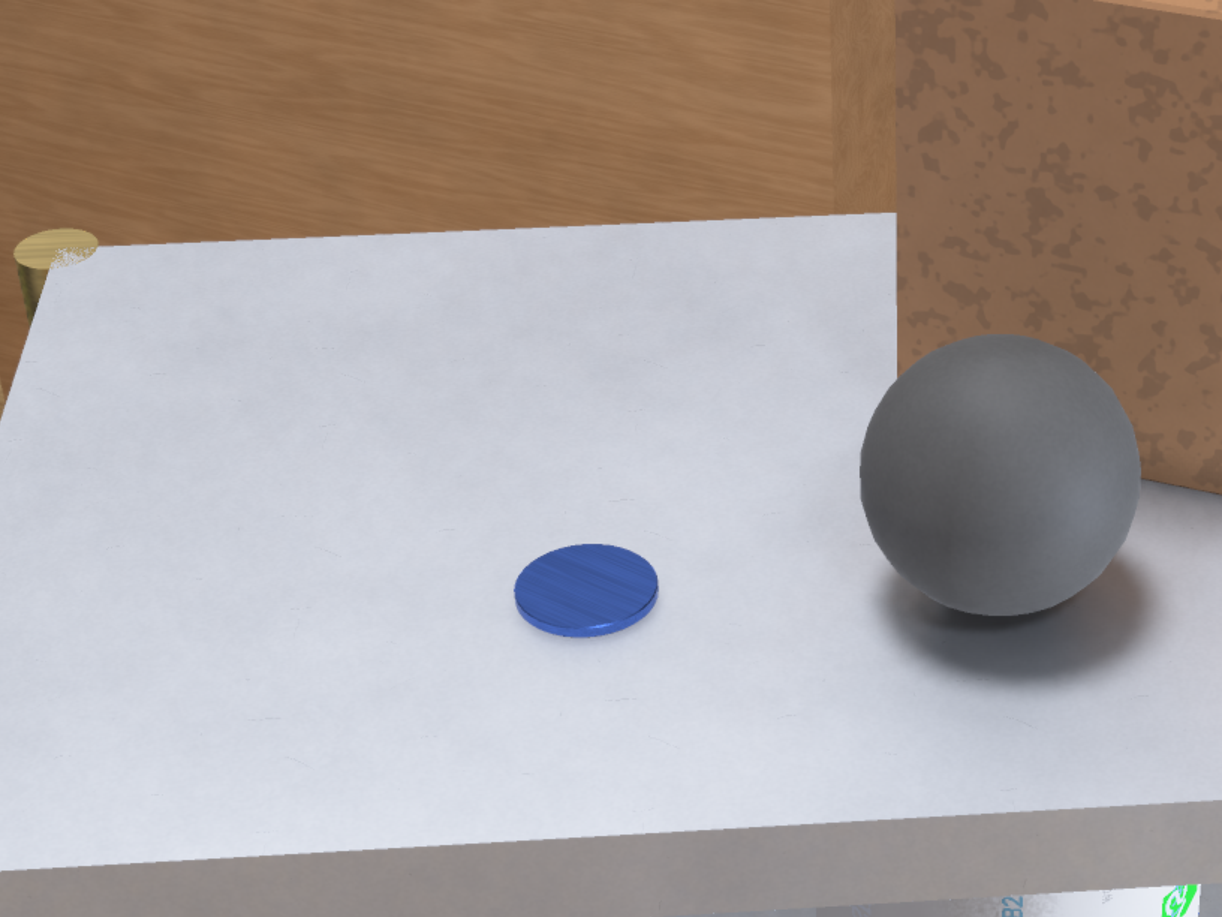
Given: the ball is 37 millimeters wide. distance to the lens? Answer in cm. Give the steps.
Actual size: about 3.7 cm (your figure)
Opposite edges: (860, 474), (1140, 474)
Size in pixels = 1140 - 860 = 280 px
Focal length: about 2830 px
Depth = focal length * actual size / size in pixels = 2830 * 3.7 / 280 = 37.4 cm
